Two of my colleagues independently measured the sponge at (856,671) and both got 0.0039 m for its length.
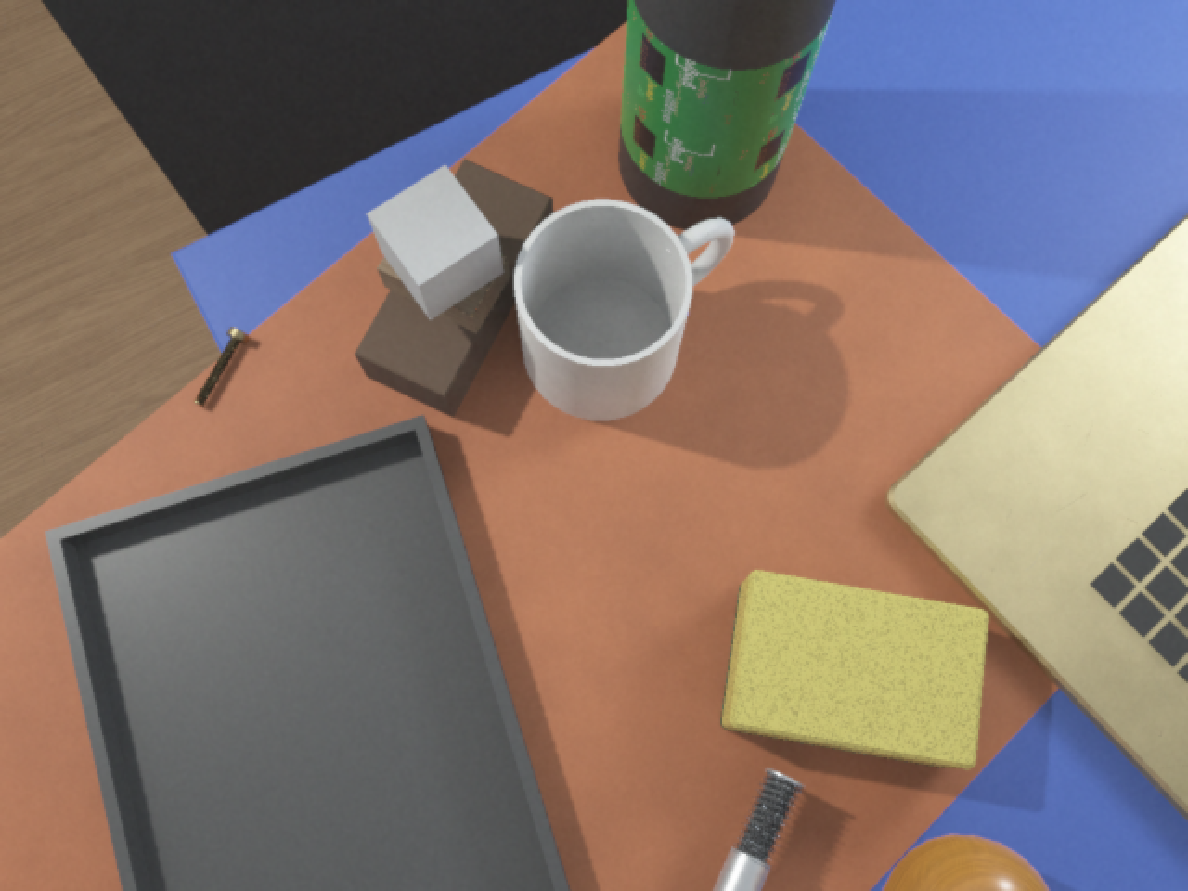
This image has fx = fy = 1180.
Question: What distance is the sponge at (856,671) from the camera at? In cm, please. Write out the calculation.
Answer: 0.0039 m can't be right, so I'll go by the picture.
Real size: about 11.5 cm
Edges: (732, 648), (981, 692)
Size in pixels = sqrt((981 - 732)^2 + (692 - 648)^2) = 253 px
Depth = focal length * real size / size in pixels = 1180 * 11.5 / 253 = 53.6 cm
